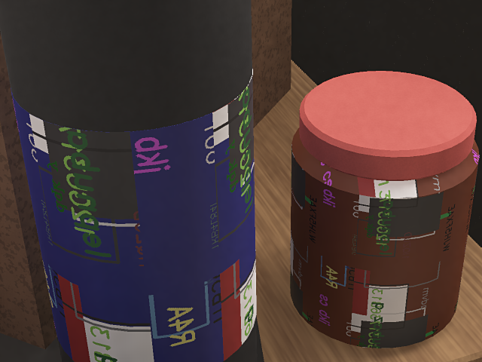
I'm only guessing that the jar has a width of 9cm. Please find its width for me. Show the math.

Distance from the camera ≈ 39.7 cm
Edges: (290, 208), (470, 211)
Apparent size = √((470 - 290)² + (211 - 208)²) = 180 px
Focal length ≈ 870 px
Physical size = distance from the camera · apparent size / focal length = 39.7 · 180 / 870 = 8.2 cm
